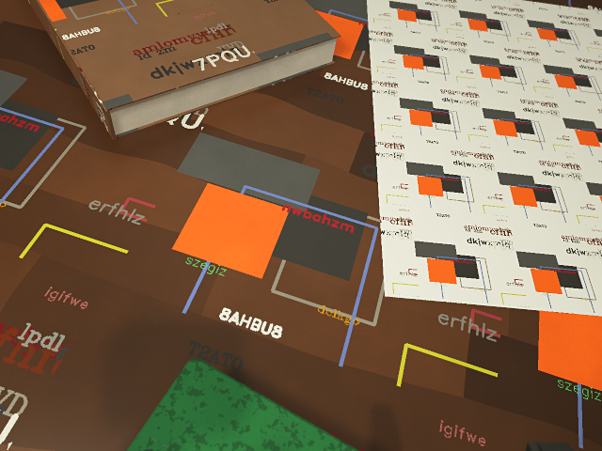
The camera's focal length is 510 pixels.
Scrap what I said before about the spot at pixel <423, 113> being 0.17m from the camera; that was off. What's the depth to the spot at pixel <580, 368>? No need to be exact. 0.25m
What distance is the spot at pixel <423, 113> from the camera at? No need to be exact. 0.34m
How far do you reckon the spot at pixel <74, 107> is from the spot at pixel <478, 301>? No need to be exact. 0.26m
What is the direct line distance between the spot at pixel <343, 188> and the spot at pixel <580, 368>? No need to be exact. 0.15m
